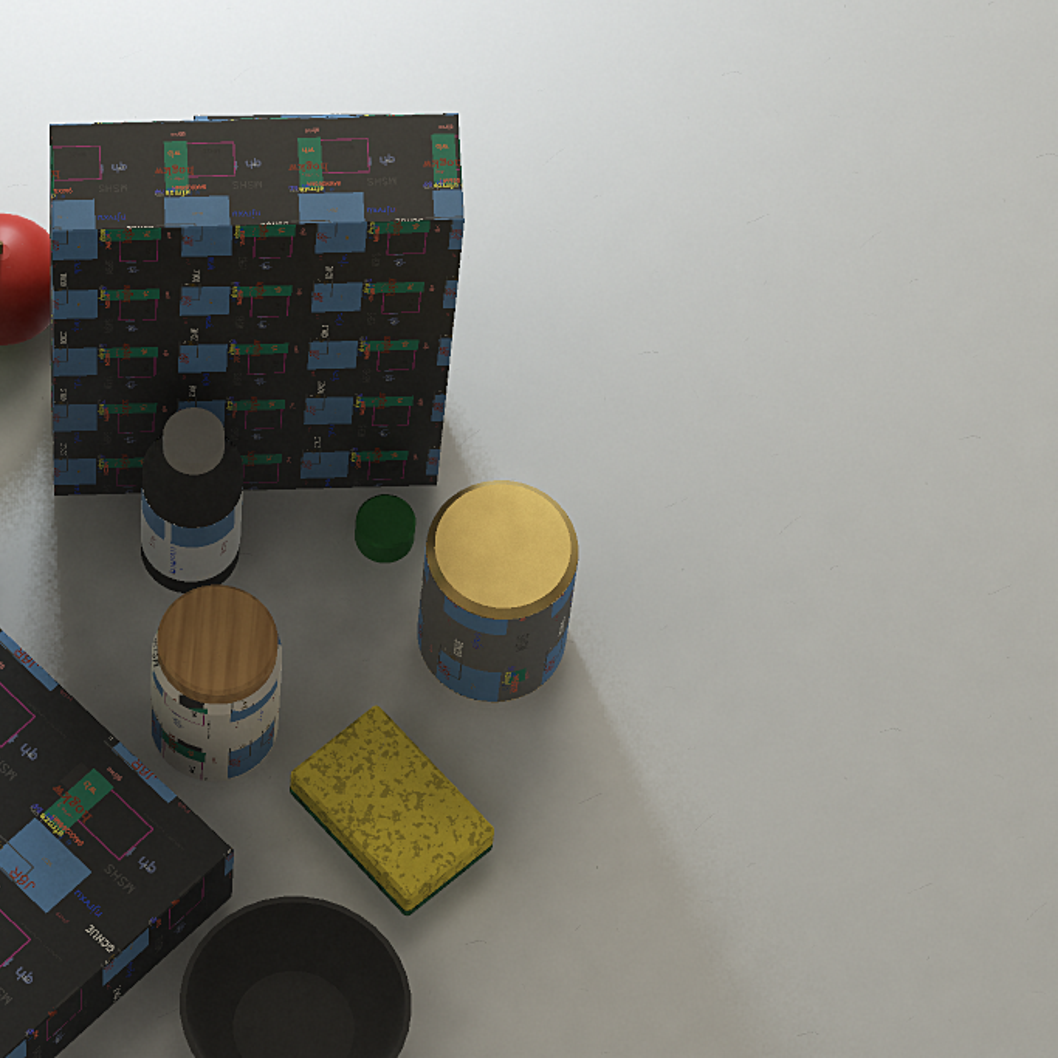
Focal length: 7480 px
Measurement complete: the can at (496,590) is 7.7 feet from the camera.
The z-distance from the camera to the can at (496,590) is 7.7 feet.
